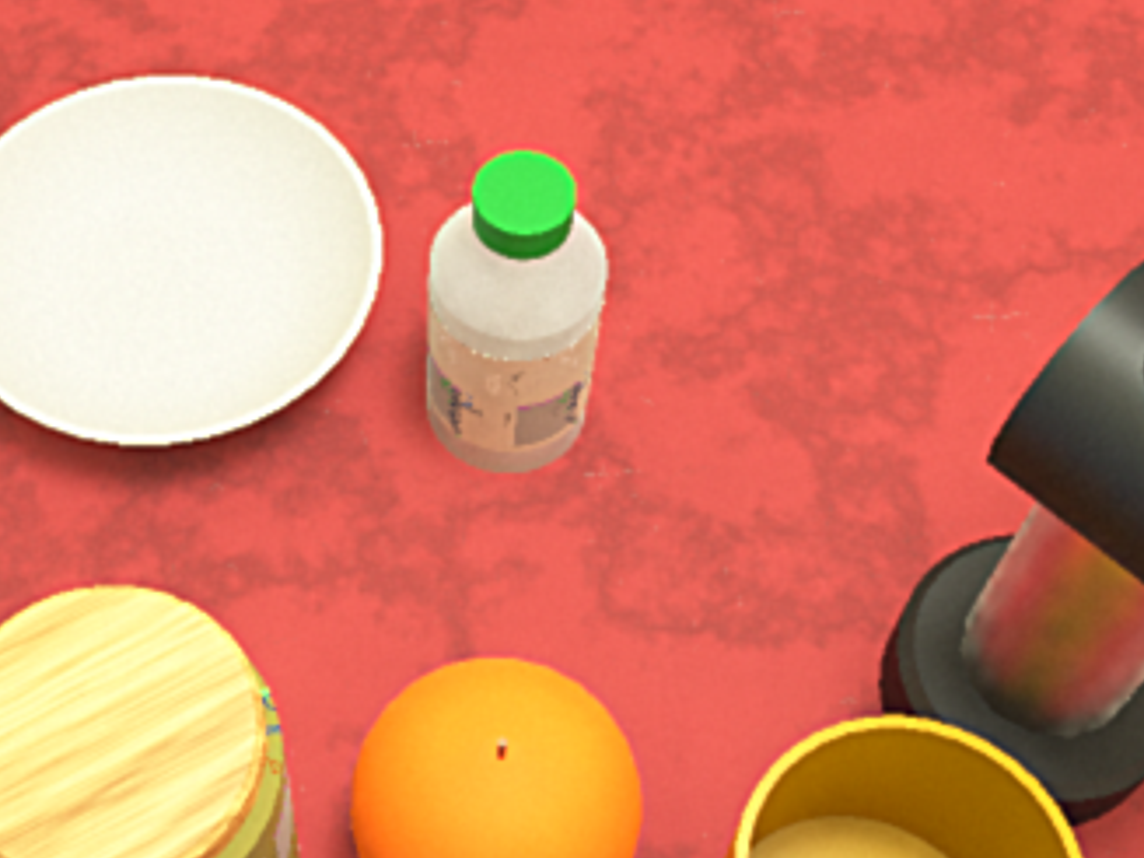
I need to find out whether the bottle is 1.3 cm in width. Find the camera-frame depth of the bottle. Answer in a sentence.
I'd say 58.3 cm.

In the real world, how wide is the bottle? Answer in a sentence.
It measures about 5.2 cm.

